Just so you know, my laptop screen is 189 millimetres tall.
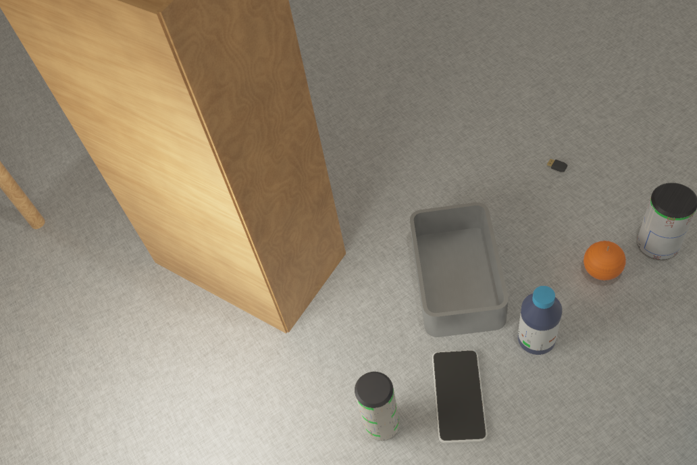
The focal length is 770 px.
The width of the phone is 69 millimetres.
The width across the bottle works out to 55 millimetres.
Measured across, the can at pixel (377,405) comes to 49 millimetres.
